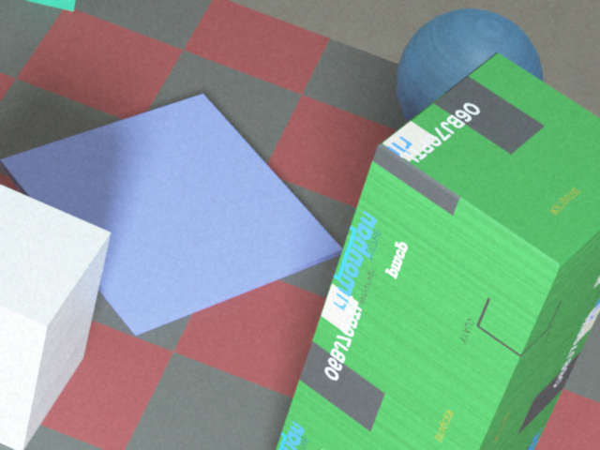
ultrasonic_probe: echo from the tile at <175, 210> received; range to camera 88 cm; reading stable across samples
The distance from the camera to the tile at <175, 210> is 88 cm.
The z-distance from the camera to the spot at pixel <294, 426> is 72.4 cm.
